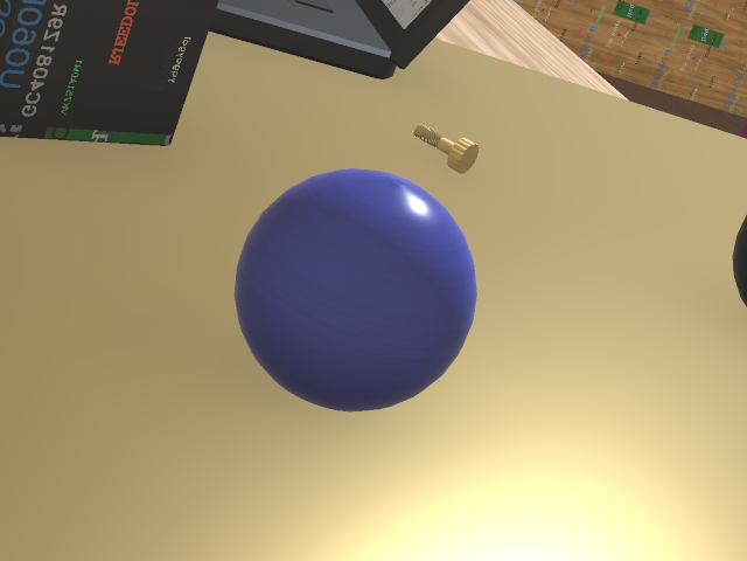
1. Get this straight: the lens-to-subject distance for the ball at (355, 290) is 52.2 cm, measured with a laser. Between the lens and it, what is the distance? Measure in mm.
522 mm
